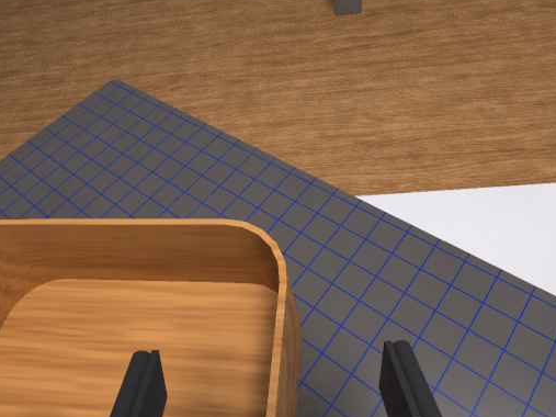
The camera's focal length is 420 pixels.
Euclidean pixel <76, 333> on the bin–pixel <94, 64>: 158.3 cm
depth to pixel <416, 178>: 109 cm
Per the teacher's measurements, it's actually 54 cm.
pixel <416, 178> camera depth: 54 cm
